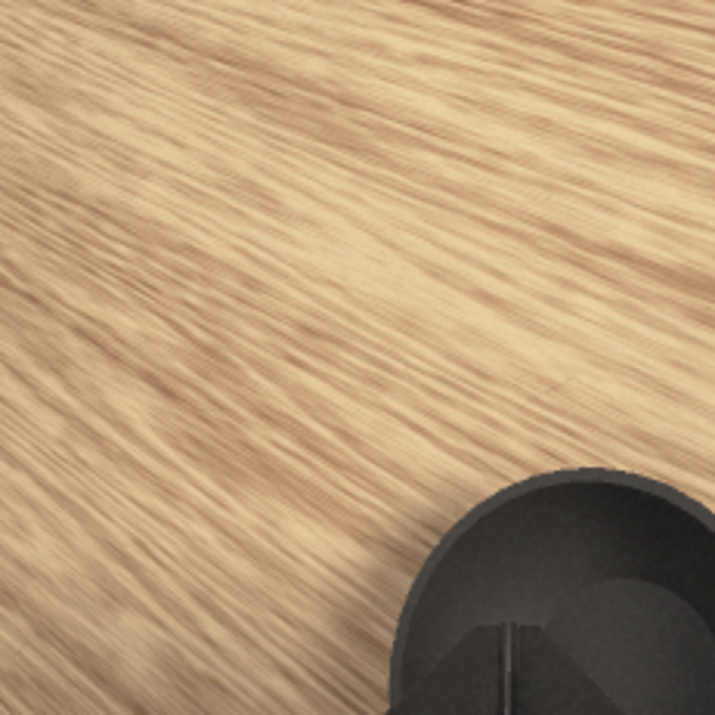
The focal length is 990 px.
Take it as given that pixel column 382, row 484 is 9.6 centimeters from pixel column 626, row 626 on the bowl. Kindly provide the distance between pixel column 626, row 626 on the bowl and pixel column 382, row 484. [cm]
Straight line: 9.6 cm.
